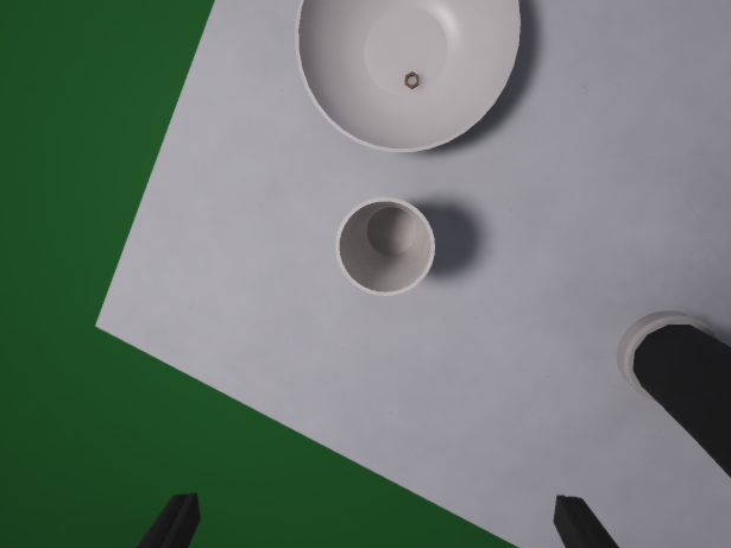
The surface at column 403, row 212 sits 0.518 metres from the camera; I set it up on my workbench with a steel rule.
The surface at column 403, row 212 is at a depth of 0.518 metres.
